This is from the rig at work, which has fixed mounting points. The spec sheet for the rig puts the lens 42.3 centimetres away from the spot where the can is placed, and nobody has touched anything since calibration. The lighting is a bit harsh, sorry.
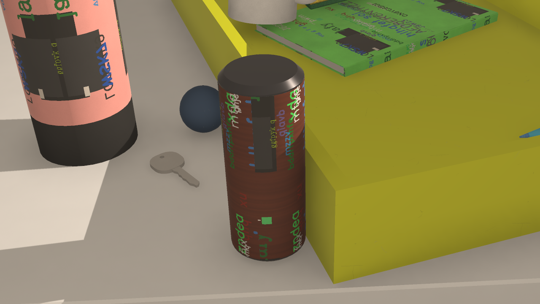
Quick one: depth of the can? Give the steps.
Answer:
Depth = 42.3 cm, as given
No estimate is needed, so the answer is 42.3 cm.
